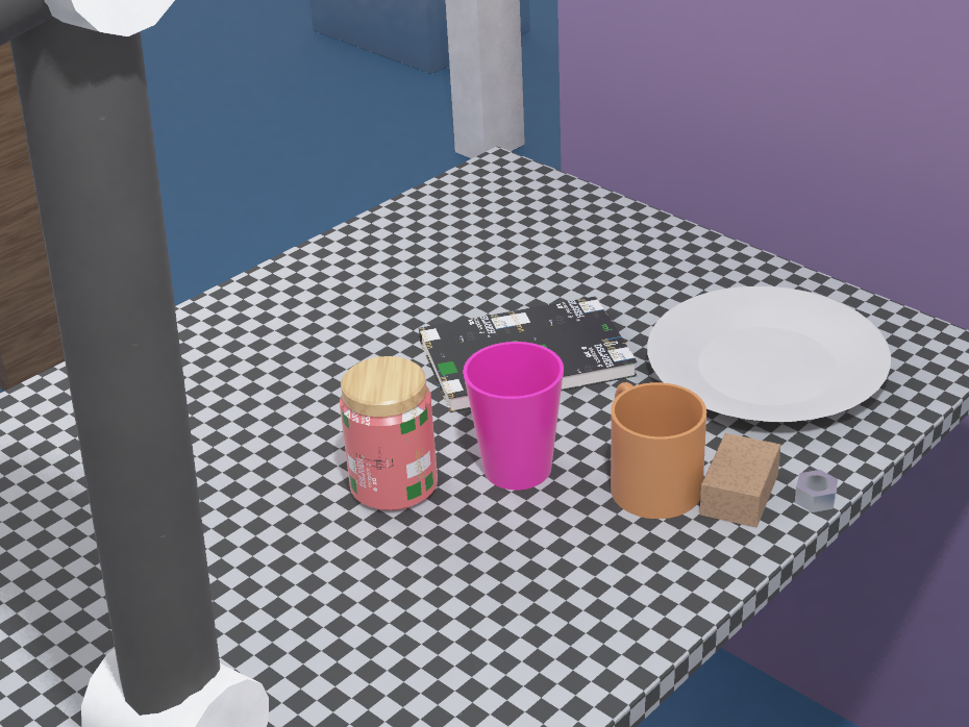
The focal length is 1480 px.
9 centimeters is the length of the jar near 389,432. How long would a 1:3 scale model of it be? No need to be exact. 3 centimeters
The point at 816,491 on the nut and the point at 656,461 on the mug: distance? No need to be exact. ~10 centimeters
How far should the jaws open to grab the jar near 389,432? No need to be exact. ~5 centimeters
